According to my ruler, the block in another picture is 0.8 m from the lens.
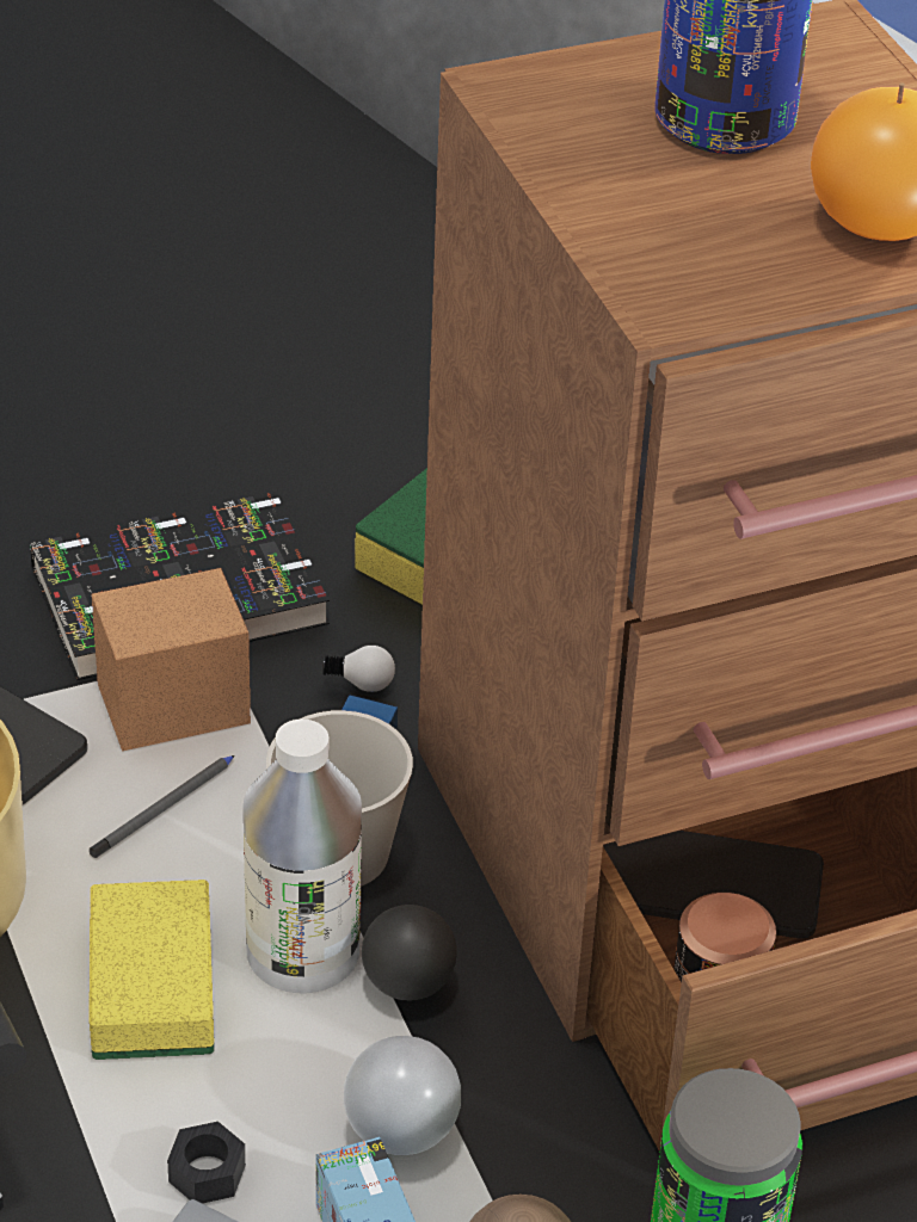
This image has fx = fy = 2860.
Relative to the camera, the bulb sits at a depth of 1.9 m.
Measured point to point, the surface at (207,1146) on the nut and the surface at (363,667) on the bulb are 0.4 m apart.
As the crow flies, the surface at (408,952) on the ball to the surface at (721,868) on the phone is 0.2 m.
